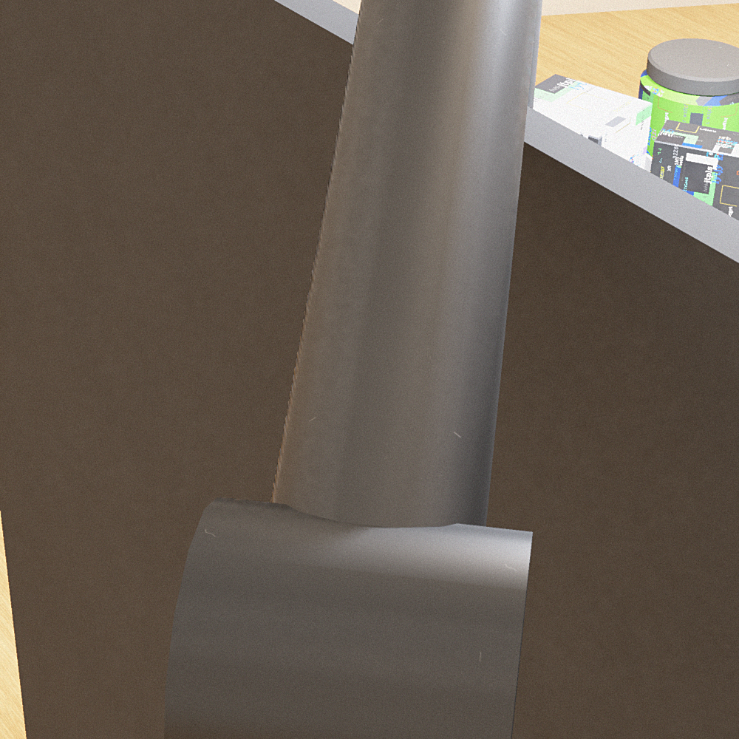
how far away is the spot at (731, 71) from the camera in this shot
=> Looks like 1.28 m.
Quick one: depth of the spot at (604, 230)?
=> I'd estimate 0.564 m.
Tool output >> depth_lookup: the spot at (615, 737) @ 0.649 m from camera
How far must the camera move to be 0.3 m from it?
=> That comes to 0.349 m.
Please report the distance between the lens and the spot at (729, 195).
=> 1.108 m from the camera.
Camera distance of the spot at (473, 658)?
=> The depth is 0.394 m.
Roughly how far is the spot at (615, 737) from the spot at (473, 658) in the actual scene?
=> It comes to 0.274 m.
